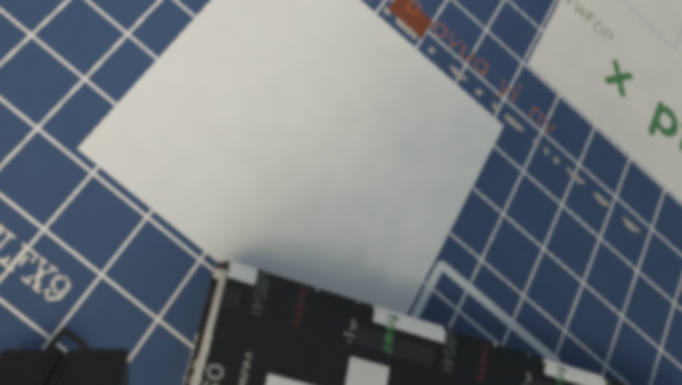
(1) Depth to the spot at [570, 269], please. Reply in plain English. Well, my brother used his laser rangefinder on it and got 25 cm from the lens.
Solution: That's 25 cm.
